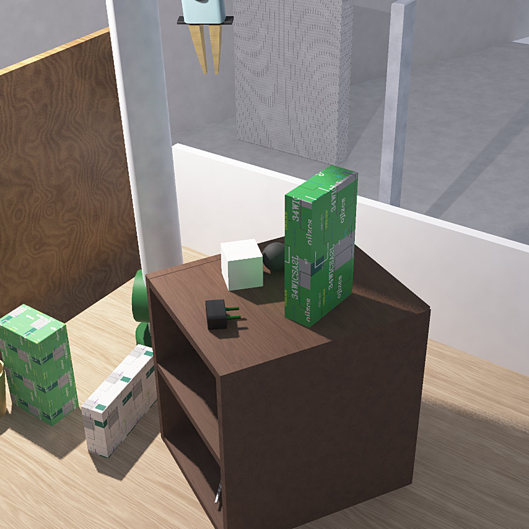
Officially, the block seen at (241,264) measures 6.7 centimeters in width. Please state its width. 6.7 centimeters.
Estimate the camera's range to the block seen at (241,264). 144.7 centimeters.
